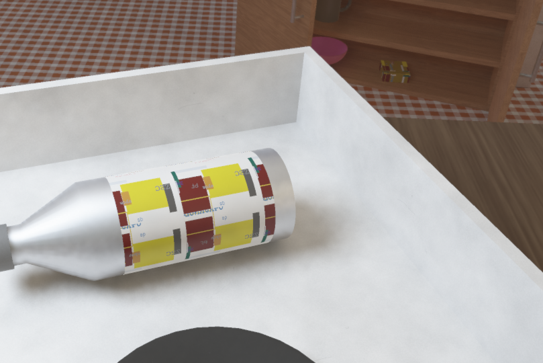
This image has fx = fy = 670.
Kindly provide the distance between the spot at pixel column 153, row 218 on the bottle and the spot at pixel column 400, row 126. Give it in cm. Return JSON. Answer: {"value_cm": 30.9}
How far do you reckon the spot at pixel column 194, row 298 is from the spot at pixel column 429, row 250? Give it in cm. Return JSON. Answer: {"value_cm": 16.3}
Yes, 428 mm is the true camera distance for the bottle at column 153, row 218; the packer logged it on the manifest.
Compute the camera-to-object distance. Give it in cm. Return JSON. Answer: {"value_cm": 42.8}
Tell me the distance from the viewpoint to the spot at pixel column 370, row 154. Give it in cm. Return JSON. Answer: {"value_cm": 52.4}
